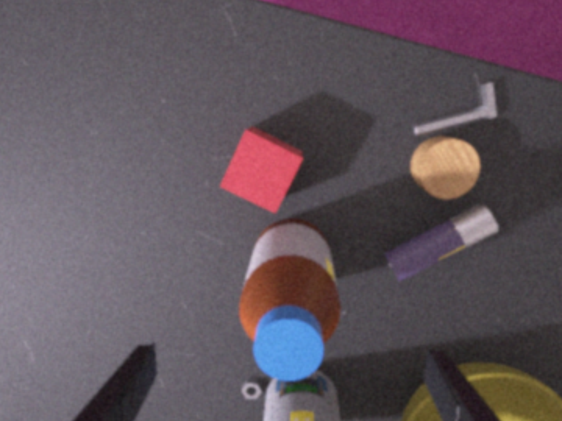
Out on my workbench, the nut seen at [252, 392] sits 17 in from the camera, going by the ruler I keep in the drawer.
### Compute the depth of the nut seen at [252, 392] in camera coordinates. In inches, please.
17 in

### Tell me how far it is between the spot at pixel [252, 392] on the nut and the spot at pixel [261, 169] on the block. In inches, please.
8.9 in

